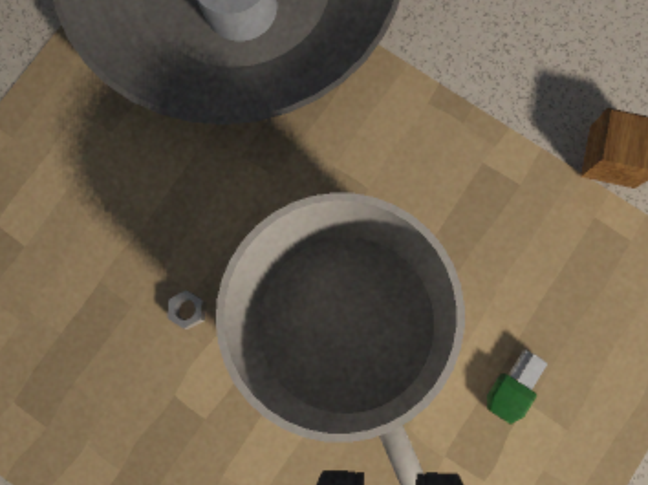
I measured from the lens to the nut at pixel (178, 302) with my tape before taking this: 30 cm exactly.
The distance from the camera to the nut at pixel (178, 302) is 30 cm.
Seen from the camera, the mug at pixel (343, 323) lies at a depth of 30 cm.
